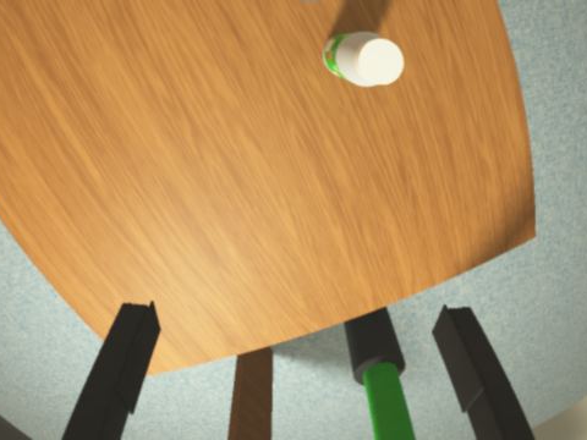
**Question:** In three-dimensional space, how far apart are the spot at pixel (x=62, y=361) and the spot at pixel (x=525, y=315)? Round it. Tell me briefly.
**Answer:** roughly 311 cm

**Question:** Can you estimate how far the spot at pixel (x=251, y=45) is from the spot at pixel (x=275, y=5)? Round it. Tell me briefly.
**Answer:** About 5 cm.

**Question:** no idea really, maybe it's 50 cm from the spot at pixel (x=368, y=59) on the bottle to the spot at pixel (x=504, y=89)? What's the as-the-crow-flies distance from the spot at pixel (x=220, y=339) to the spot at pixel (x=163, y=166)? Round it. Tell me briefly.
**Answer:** 28 cm

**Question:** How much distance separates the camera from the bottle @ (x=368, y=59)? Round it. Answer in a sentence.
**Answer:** The bottle @ (x=368, y=59) sits about 20 cm away.

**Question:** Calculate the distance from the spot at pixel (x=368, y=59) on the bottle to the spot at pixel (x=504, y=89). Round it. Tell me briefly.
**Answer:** Around 24 cm.

